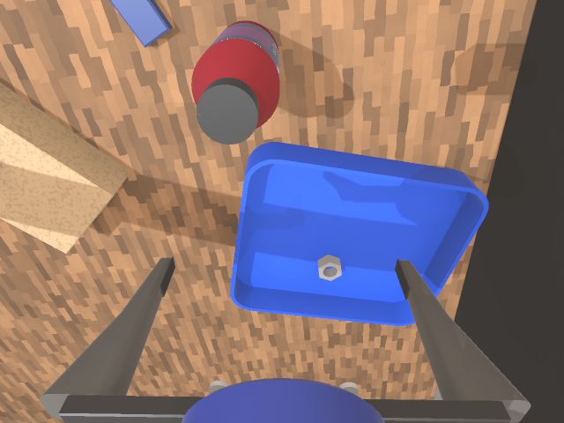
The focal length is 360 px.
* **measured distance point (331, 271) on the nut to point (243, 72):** 28.6 centimeters
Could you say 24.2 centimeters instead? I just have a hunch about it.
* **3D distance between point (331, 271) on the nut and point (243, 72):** 28.6 centimeters
